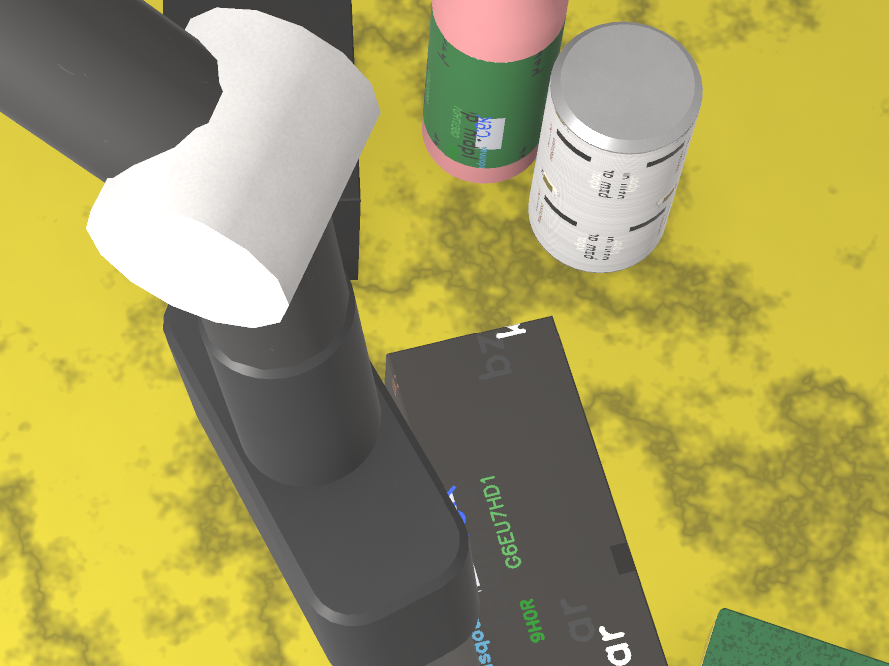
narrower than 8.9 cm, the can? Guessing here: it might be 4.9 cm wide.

yes

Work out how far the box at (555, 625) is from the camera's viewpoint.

79.8 cm

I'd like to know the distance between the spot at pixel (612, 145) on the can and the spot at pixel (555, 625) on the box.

27.3 cm

